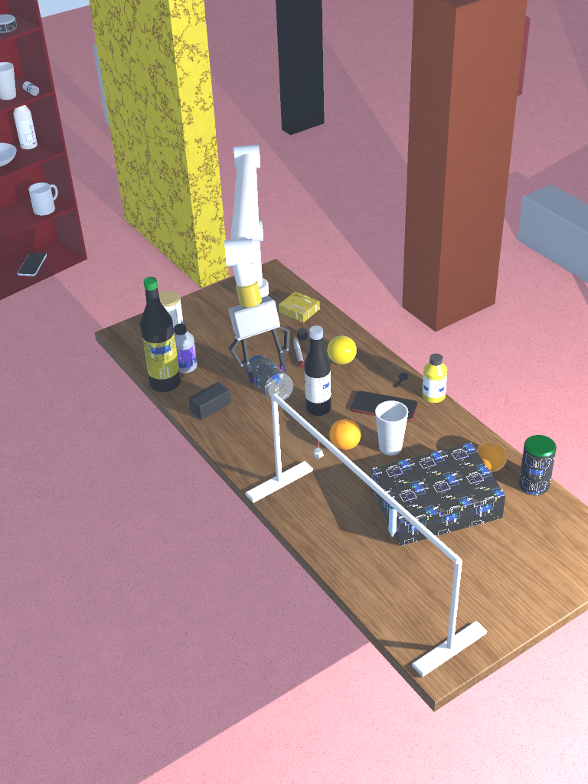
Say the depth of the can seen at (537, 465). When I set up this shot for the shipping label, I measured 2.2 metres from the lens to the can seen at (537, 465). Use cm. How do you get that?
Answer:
Depth = 220.0 cm (given)
Answer: 220.0 cm
